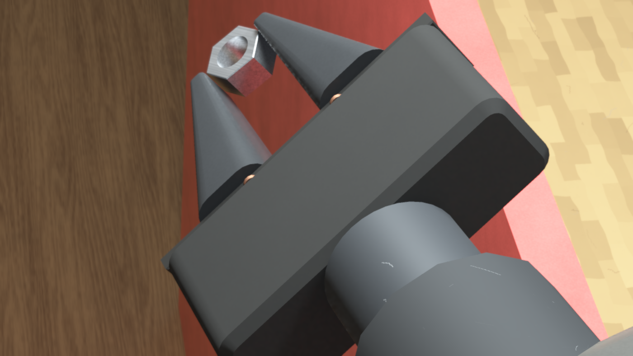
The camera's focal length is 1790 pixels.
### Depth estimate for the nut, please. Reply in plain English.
About 22.3 inches.

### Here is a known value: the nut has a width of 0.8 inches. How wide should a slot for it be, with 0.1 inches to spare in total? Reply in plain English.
It works out to 0.9 inches.

